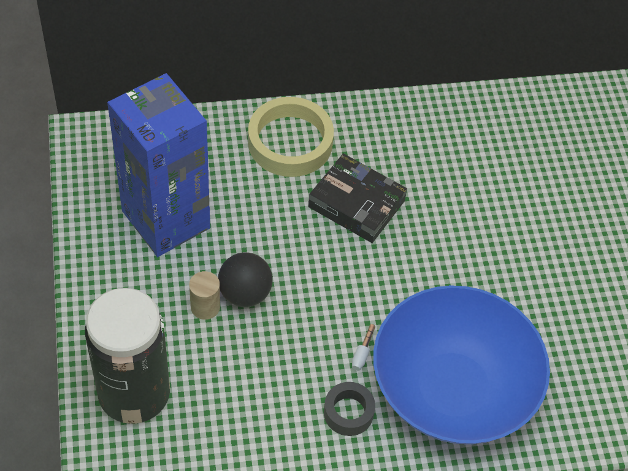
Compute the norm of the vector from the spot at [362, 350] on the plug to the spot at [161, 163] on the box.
0.28 meters
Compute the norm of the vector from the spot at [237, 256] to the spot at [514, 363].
0.3 meters
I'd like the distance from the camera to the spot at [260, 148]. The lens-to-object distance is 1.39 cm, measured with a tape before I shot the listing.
That 1.39 cm doesn't fit this picture. I'd estimate 1.39 meters.
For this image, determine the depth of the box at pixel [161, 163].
1.2 meters
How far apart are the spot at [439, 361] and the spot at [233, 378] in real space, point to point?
0.21 meters
